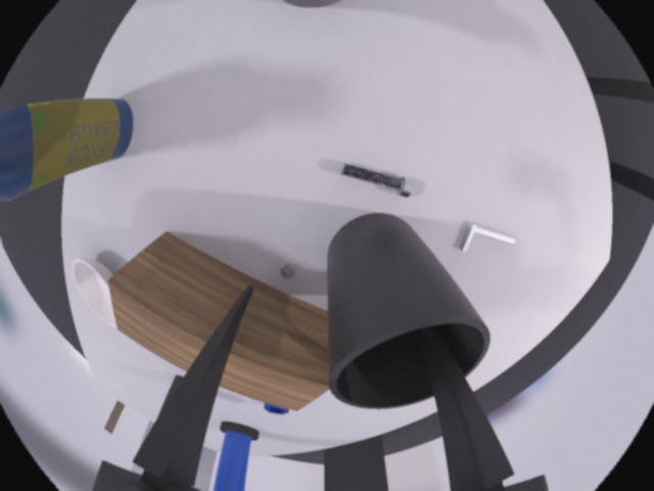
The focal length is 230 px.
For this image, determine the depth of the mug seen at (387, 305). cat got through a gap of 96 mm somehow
Somewhere near 71 mm.
